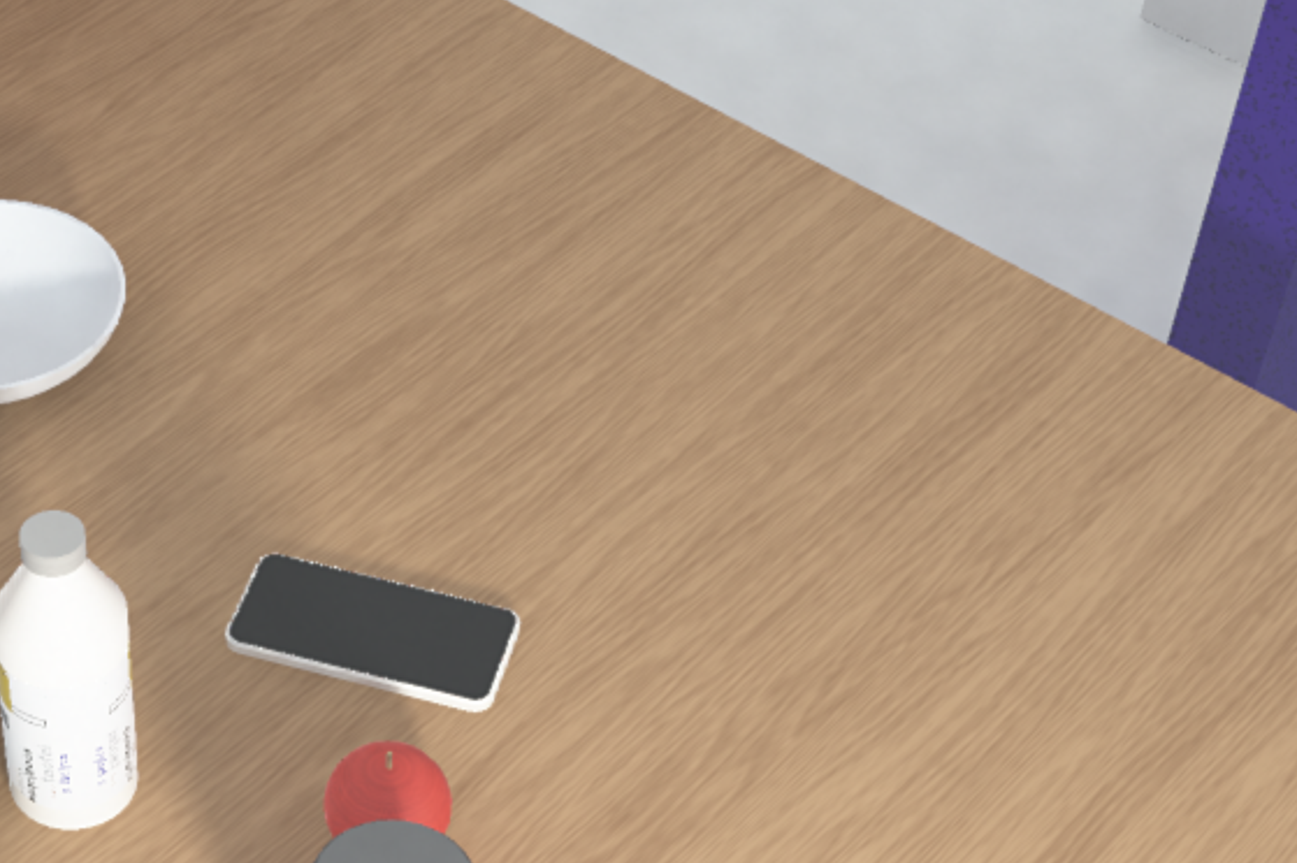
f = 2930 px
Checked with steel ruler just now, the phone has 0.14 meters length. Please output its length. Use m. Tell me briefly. It's 0.14 meters long.
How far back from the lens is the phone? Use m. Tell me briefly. 1.49 meters.
